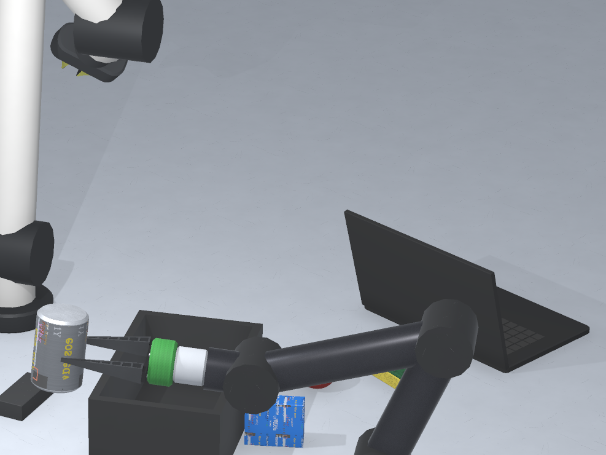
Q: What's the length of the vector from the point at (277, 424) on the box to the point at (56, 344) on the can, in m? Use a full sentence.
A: The Euclidean distance from the point at (277, 424) on the box to the point at (56, 344) on the can measures 0.45 m.
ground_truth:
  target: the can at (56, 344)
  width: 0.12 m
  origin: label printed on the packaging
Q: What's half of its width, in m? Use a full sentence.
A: It works out to 0.06 m.
